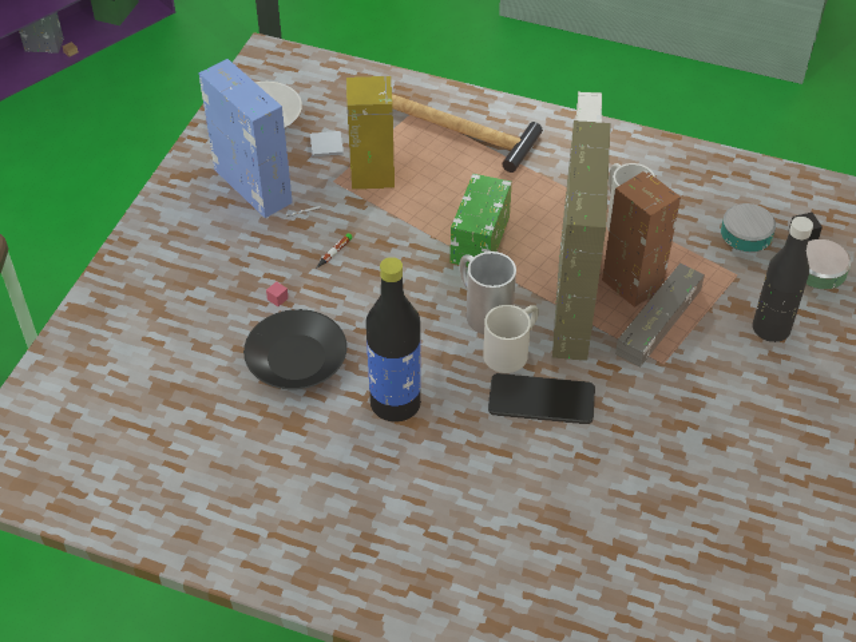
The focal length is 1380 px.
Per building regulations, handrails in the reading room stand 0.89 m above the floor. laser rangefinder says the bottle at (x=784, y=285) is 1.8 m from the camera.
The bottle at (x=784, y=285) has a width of 0.05 m.
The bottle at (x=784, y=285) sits 1.8 m from the camera.
